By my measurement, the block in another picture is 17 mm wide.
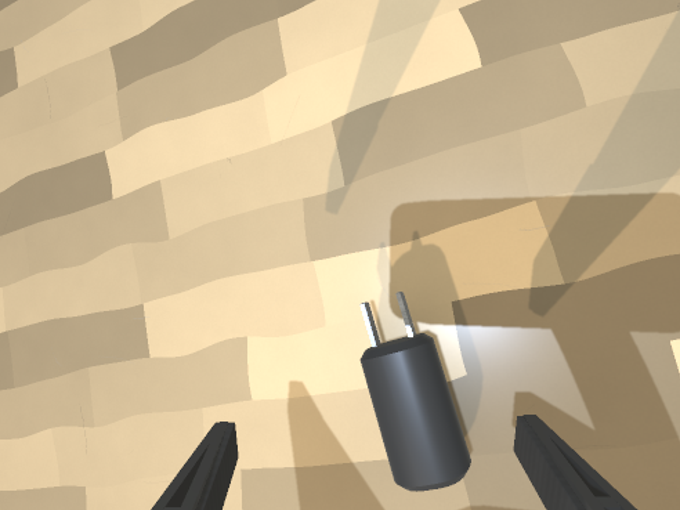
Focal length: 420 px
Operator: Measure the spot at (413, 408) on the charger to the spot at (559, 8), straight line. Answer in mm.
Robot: Around 140 mm.
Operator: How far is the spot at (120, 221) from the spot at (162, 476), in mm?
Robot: Around 114 mm.
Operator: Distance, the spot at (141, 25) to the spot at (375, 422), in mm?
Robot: Around 206 mm.
